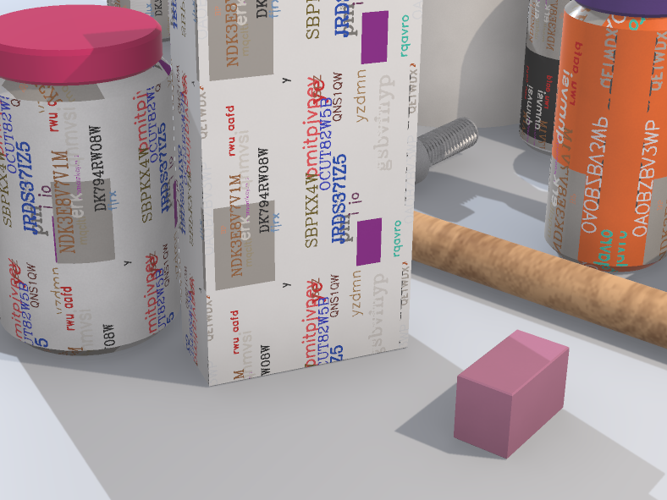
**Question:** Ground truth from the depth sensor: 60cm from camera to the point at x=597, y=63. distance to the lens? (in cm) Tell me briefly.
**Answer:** The depth of the point at x=597, y=63 is 60cm.

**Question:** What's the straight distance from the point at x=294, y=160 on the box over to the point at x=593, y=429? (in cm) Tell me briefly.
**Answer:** From the point at x=294, y=160 on the box to the point at x=593, y=429 it is 16.4cm.

